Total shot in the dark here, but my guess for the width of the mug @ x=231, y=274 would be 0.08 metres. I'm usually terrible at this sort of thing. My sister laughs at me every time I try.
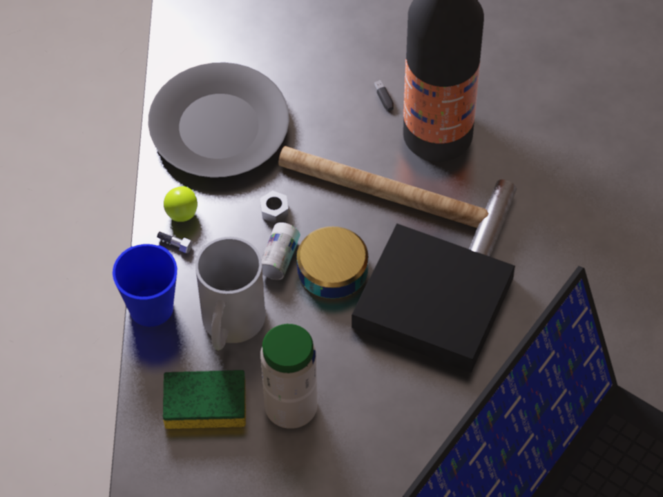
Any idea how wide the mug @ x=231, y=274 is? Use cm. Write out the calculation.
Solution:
Distance from the camera ≈ 221.1 cm
Endpoints: (199, 296), (263, 288)
Apparent span = √((263 − 199)² + (296 − 288)²) = 64 px
Focal length ≈ 1940 px
Physical span = distance from the camera × apparent span ÷ focal length = 221.1 × 64 ÷ 1940 = 7.3 cm
